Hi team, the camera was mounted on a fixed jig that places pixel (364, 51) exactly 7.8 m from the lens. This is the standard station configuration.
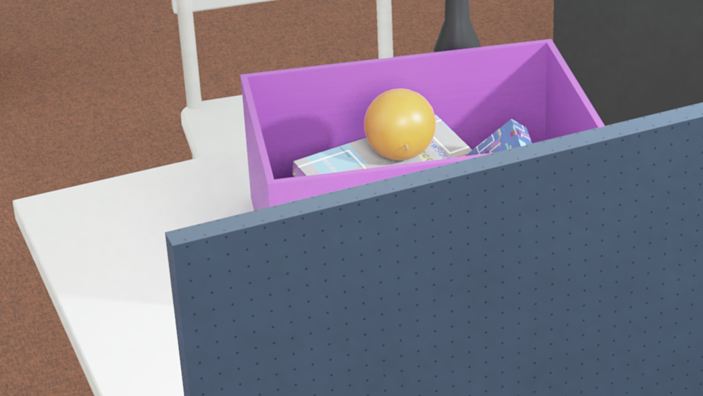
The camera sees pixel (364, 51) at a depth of 7.8 m.
